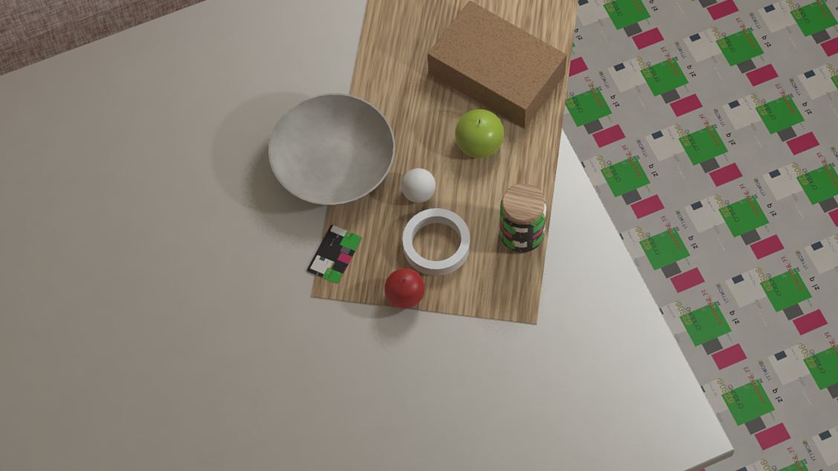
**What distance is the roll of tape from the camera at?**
2.81 meters

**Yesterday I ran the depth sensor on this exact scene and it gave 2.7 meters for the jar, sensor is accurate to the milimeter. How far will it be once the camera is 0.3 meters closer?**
2.4 meters

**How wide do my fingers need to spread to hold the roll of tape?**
0.1 meters

